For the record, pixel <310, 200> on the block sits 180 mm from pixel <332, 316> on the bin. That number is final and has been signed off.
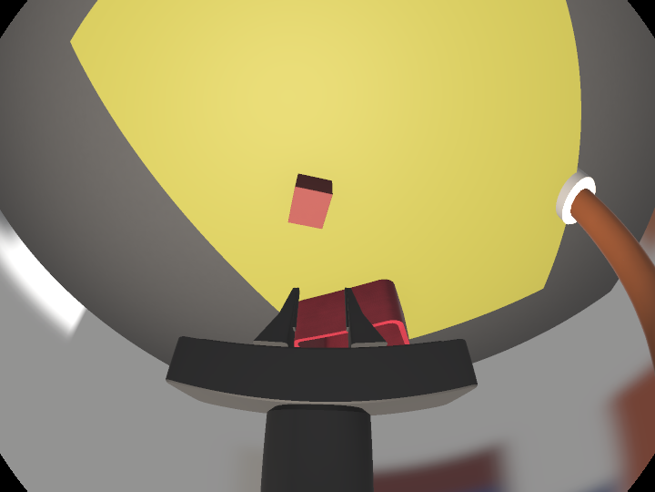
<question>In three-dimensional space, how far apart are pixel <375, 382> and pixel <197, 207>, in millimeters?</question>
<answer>266</answer>
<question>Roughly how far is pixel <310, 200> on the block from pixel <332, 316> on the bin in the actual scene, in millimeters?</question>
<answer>180</answer>
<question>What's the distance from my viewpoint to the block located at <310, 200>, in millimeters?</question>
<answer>223</answer>
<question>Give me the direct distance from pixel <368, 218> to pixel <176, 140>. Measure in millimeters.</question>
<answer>231</answer>
